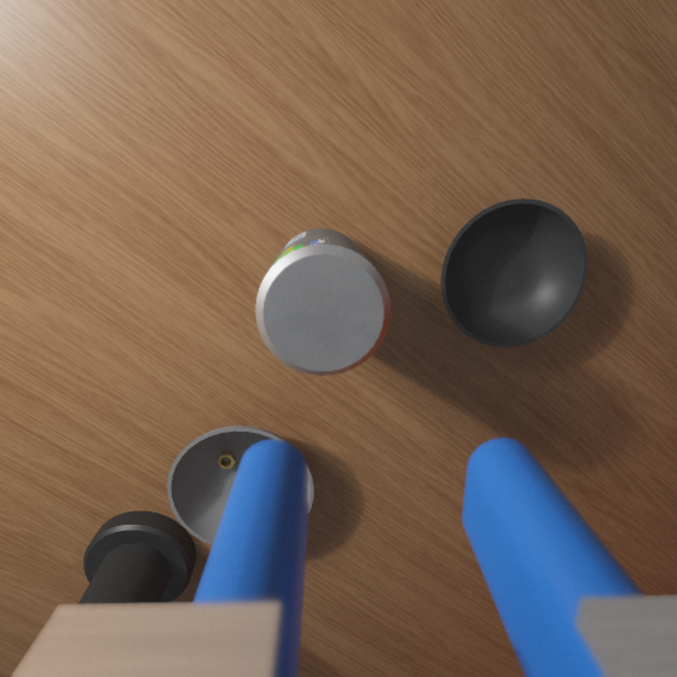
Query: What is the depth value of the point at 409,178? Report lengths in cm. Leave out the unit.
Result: 31.4
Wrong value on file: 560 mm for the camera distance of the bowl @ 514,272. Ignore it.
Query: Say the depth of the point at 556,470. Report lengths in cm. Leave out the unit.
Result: 39.3
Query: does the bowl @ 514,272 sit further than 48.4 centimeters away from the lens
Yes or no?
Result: no
